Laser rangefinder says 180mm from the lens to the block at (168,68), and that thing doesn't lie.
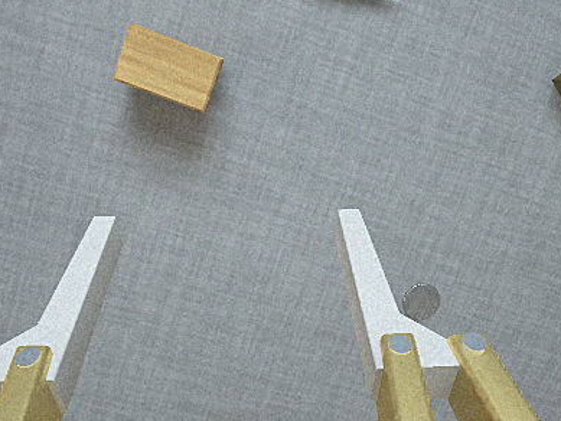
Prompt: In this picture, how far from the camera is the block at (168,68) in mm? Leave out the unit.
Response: 180

